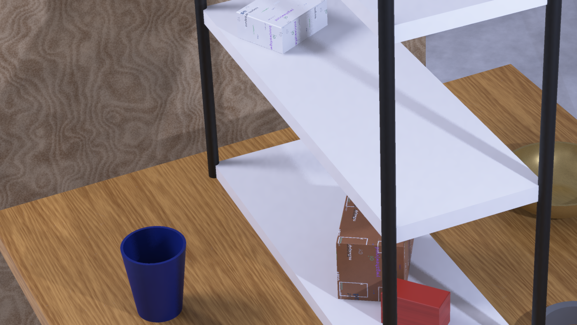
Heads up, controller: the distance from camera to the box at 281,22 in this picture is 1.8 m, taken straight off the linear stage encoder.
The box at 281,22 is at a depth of 1.8 m.
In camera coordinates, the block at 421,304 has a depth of 1.72 m.
